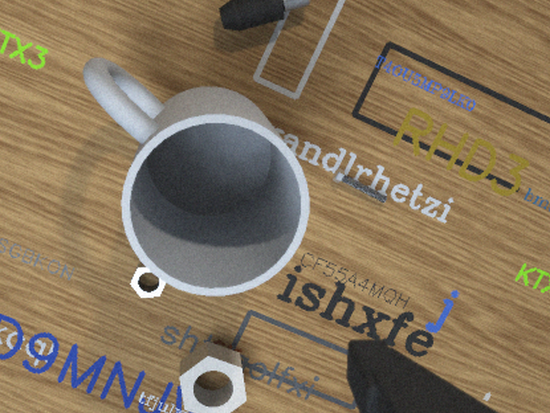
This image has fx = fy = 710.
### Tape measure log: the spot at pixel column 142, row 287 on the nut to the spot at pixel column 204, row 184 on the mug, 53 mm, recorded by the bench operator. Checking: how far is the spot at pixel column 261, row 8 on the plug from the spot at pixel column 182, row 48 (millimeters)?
It comes to 37 mm.

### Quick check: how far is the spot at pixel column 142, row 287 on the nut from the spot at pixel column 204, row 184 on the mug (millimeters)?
53 mm, going by the figure you gave.

